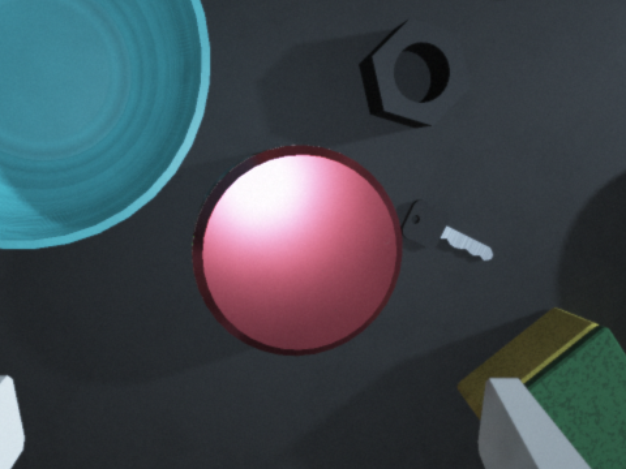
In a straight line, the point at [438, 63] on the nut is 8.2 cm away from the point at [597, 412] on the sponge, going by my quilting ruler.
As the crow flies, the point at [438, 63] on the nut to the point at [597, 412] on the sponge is 8.2 cm.
